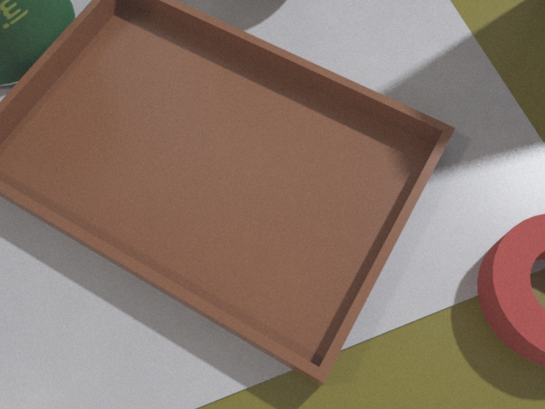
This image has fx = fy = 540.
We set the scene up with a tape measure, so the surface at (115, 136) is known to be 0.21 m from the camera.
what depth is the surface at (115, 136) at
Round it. 0.21 m
